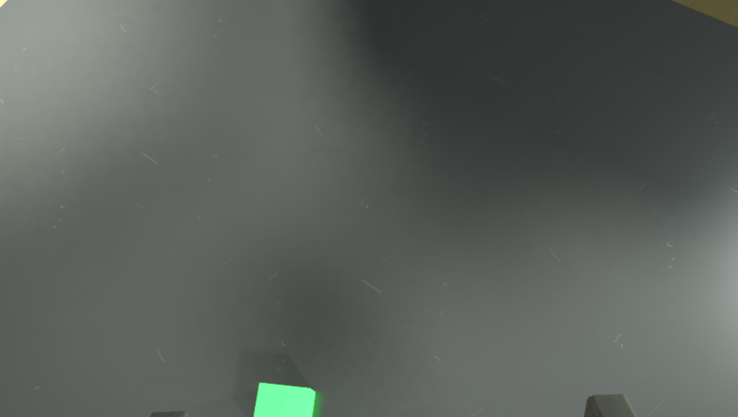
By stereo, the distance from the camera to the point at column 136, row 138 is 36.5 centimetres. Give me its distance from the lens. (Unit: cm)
36.5 centimetres
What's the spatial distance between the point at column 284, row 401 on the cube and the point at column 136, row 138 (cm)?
around 19.5 centimetres
